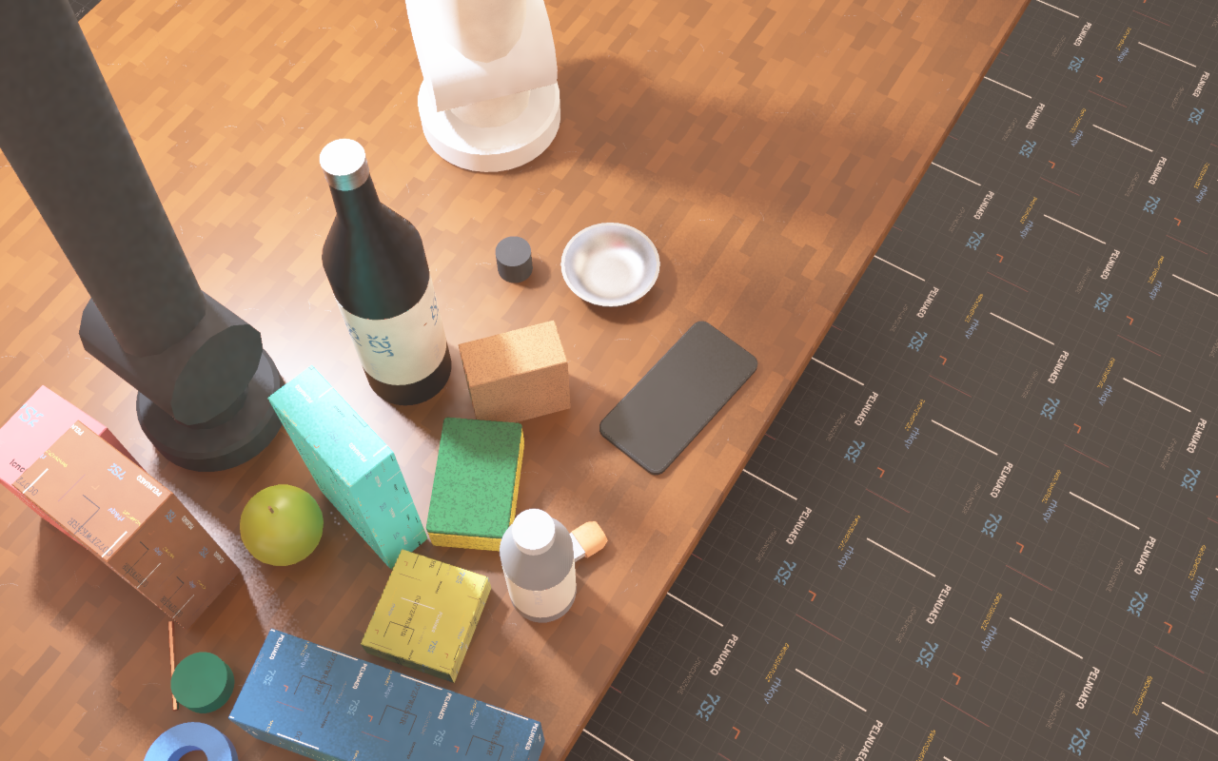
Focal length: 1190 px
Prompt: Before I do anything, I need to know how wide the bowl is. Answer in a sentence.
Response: The bowl measures 89 mm across.

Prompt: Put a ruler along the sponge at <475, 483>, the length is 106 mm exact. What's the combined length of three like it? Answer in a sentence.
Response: That comes to 318 mm.

